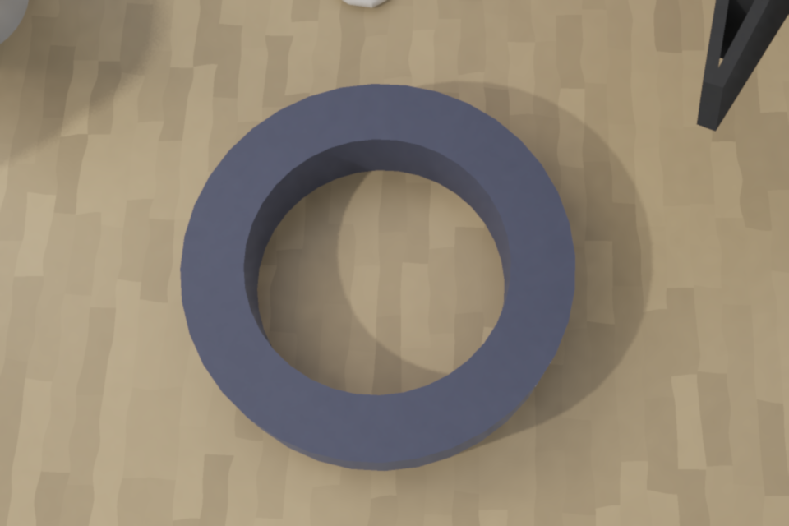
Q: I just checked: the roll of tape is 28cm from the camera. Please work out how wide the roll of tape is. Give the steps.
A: Distance from the camera ≈ 28.0 cm, as given
Edge pixels: (213, 171), (541, 376)
Apparent span = √((541 - 213)² + (376 - 171)²) = 387 px
Focal length ≈ 980 px
True span = distance from the camera × apparent span / focal length = 28.0 × 387 / 980 = 11.1 cm
